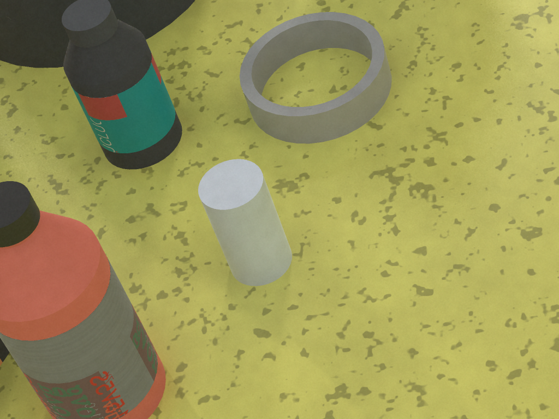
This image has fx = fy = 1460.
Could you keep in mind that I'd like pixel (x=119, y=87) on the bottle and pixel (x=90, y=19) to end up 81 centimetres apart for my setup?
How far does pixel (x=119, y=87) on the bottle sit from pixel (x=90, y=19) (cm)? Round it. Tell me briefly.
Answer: I'd say 4 centimetres.
